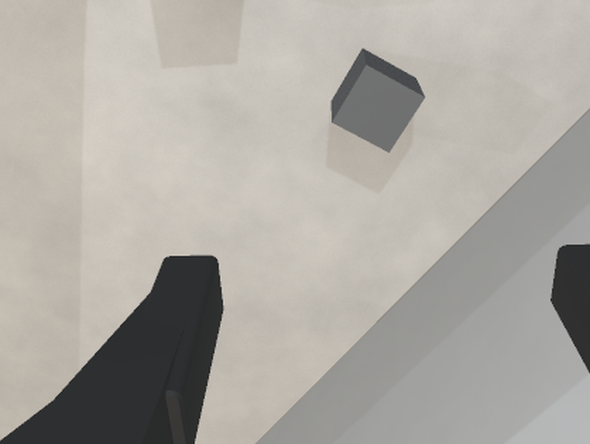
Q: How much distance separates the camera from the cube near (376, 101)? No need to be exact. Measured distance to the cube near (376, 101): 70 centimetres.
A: The stated value is 70 centimetres.
